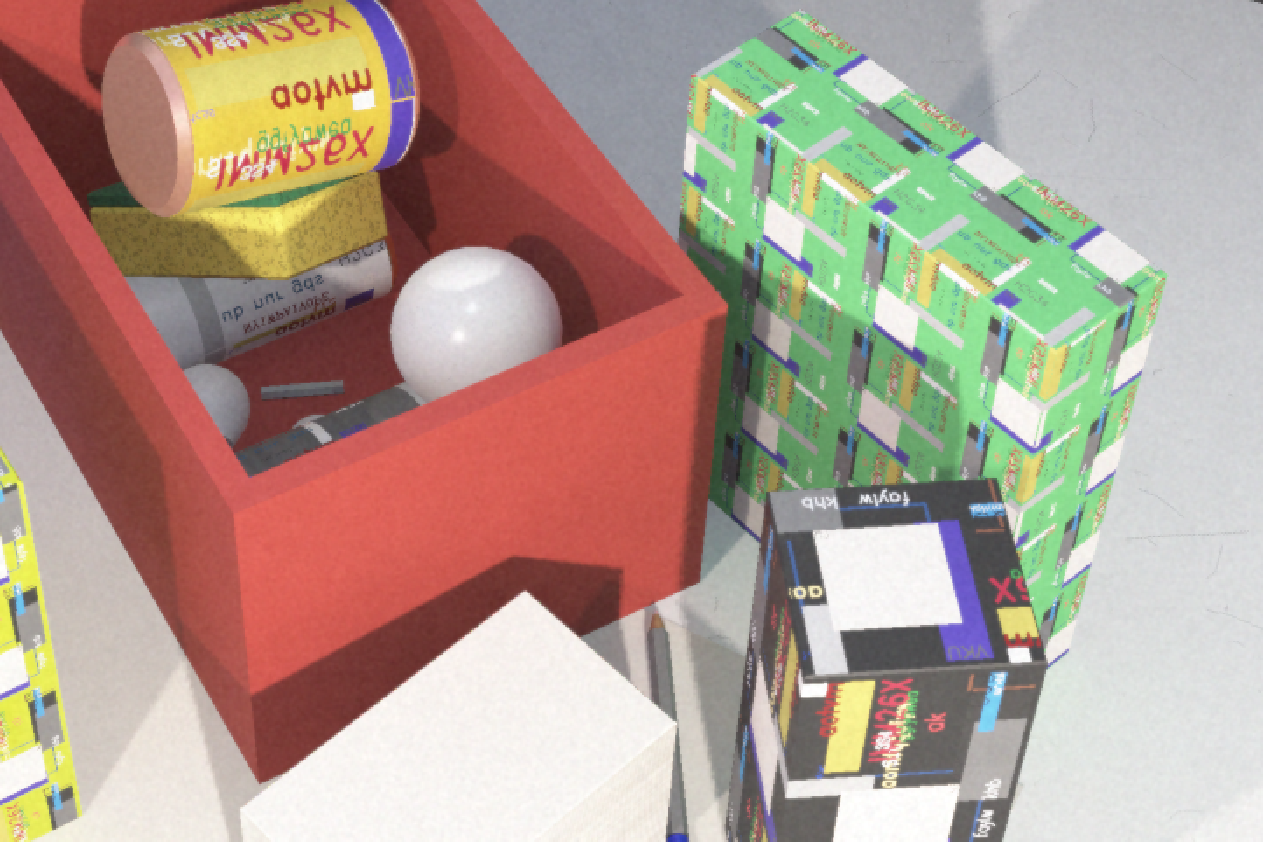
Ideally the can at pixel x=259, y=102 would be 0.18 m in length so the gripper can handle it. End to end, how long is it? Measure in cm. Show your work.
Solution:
Distance from the camera ≈ 111.5 cm
Edge pixels: (108, 133), (415, 71)
Size in the image = √((415 - 108)² + (133 - 71)²) = 313 px
Focal length ≈ 2790 px
Actual size = distance from the camera × size in the image / focal length = 111.5 × 313 / 2790 = 12.5 cm
